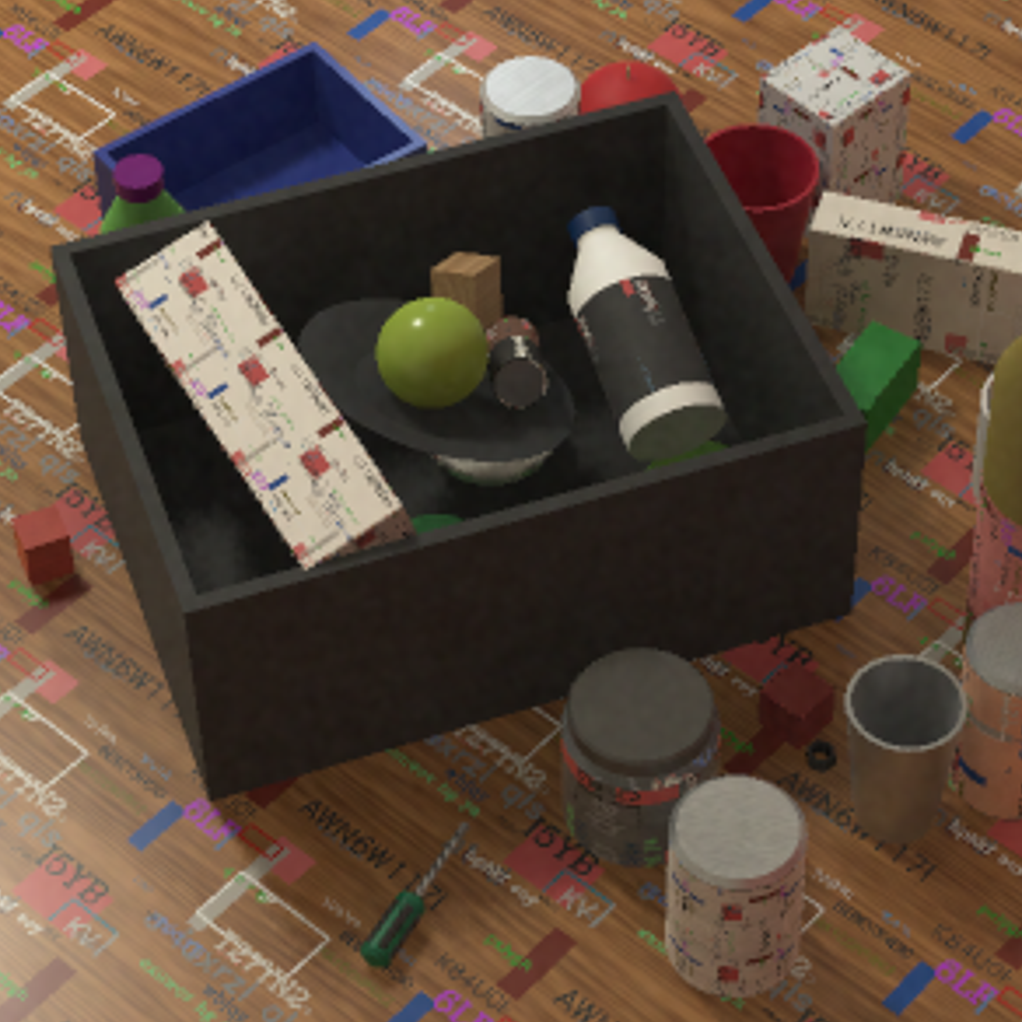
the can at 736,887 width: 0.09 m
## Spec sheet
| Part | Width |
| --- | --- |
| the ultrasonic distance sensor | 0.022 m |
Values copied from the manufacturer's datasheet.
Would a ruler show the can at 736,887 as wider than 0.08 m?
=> Yes.
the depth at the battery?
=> 2.55 m.
